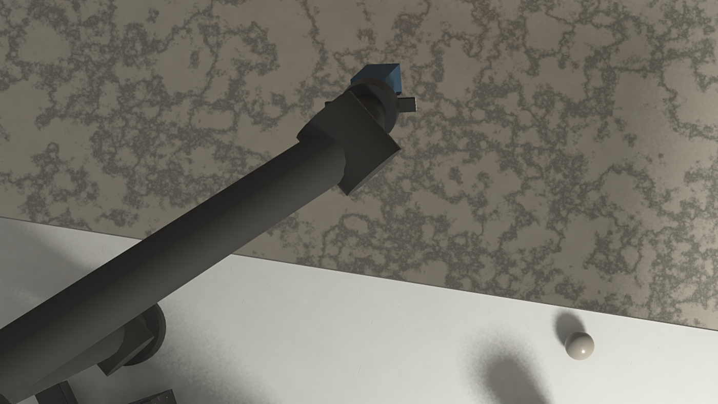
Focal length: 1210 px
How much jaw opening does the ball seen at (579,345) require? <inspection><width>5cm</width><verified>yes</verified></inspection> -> 5cm.
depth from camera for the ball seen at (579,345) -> 210cm.
